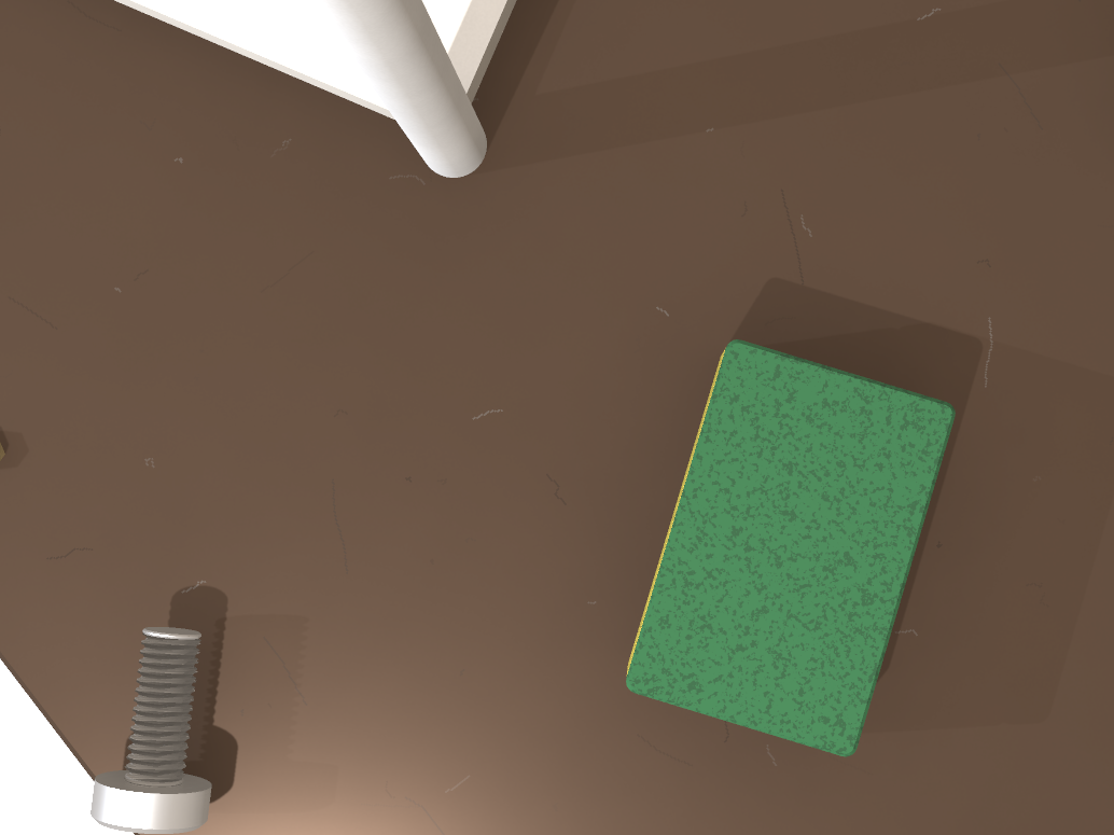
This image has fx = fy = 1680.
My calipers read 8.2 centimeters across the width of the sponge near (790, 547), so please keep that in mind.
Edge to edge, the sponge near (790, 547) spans 8.2 centimeters.
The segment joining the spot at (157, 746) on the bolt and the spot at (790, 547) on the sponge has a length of 23.2 centimeters.
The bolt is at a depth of 58.6 centimeters.
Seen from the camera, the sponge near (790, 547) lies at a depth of 56.7 centimeters.
